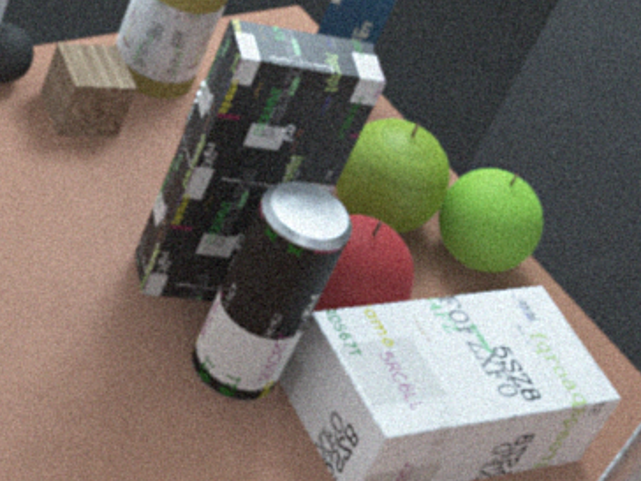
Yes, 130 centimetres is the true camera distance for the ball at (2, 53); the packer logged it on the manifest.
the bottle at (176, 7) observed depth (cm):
133.2
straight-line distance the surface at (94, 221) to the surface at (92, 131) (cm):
9.2
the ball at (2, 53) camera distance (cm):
130
